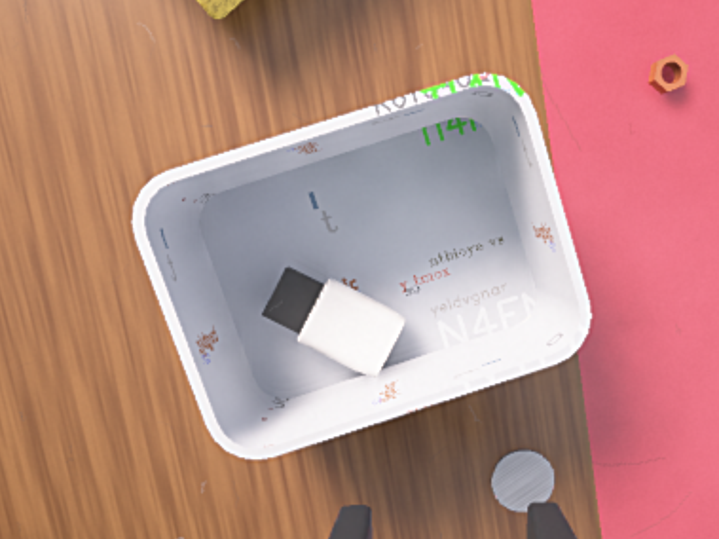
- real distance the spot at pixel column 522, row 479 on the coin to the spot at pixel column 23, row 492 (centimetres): 15.8
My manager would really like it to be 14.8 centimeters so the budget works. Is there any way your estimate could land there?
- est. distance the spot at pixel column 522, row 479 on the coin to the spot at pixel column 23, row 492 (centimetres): 15.8
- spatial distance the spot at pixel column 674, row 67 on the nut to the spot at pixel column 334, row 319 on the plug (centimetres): 12.9
